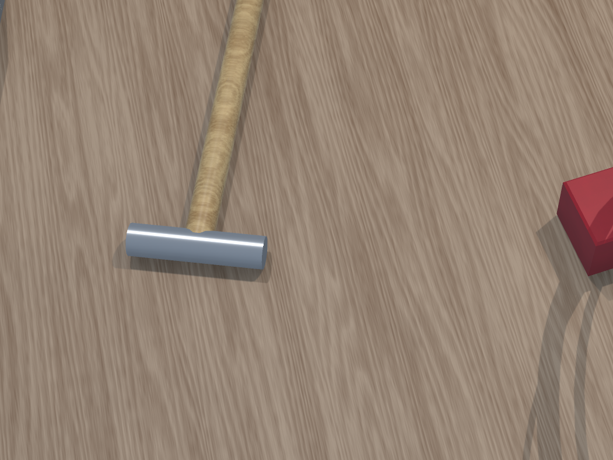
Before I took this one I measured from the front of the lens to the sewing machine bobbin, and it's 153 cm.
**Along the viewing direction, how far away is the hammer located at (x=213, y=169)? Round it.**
114 cm.

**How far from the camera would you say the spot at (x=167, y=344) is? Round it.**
109 cm.

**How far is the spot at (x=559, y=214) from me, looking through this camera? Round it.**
112 cm.

